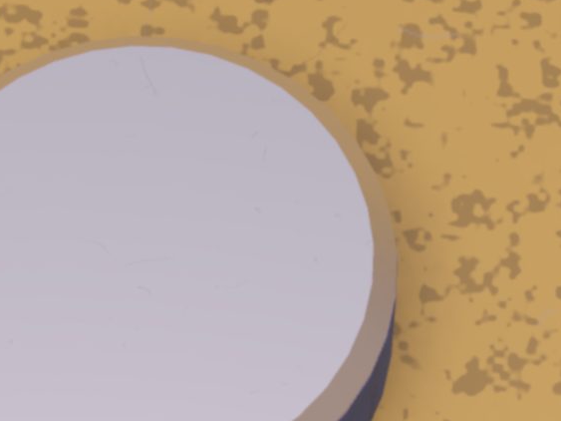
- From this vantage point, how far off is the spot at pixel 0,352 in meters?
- Approximately 0.559 meters.
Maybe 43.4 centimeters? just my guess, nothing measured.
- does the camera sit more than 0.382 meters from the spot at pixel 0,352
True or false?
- true
